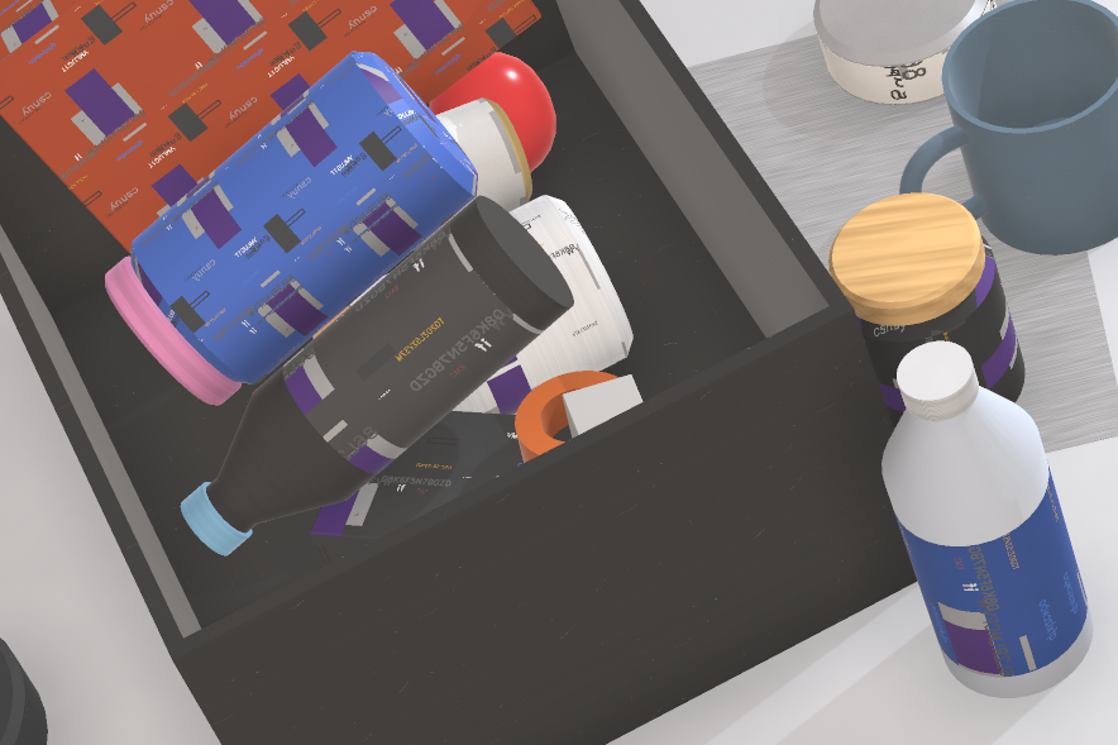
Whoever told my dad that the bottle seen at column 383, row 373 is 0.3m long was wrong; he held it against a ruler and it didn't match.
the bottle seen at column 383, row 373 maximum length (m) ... 0.2
